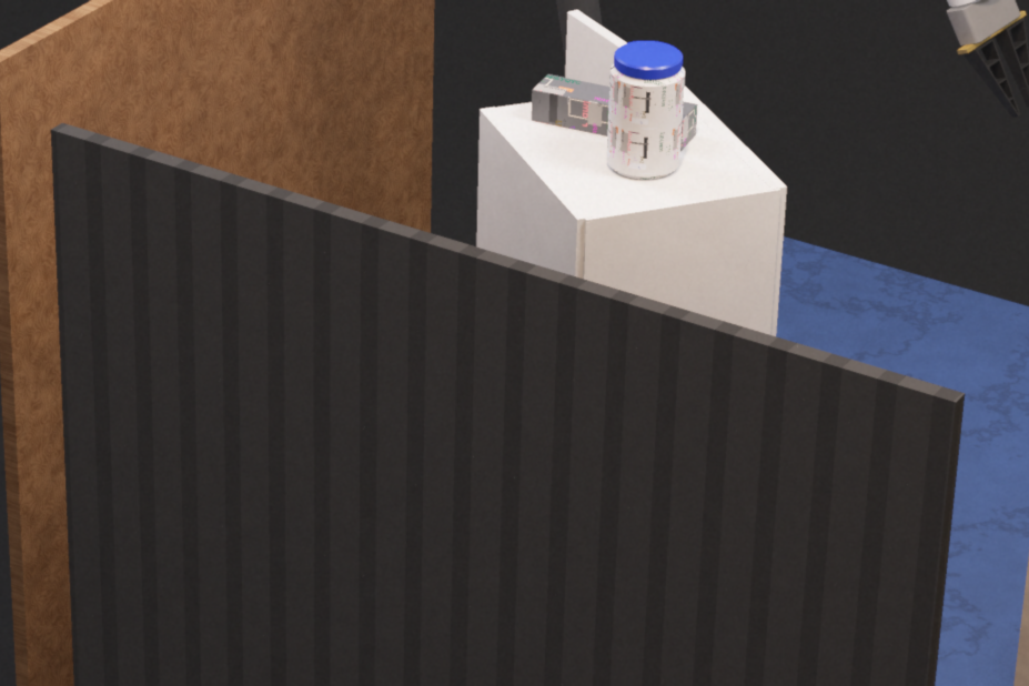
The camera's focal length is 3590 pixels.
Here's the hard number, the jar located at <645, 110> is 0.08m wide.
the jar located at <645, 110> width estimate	0.08m
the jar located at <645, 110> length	0.15m
